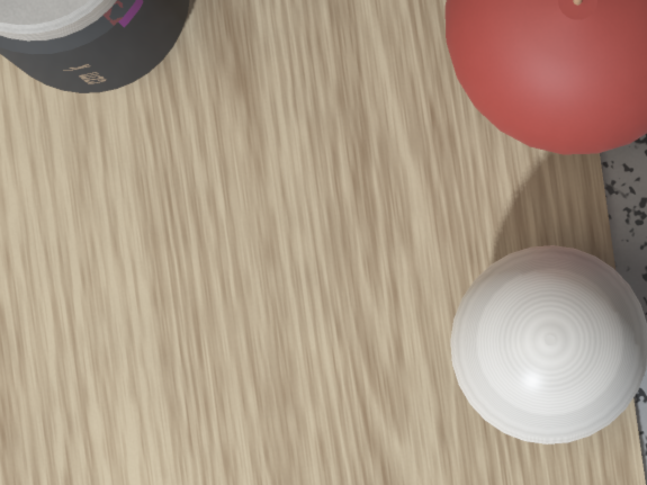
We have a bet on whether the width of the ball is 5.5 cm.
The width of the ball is 5.6 cm.
